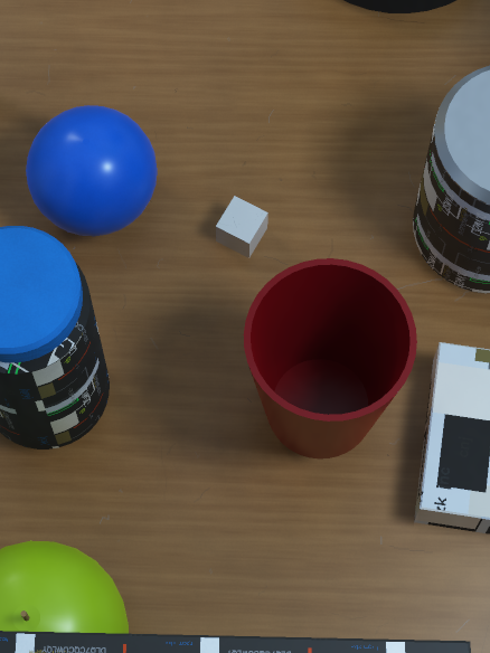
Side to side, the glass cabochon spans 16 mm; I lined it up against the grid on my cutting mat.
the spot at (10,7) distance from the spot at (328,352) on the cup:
262 mm
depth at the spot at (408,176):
865 mm
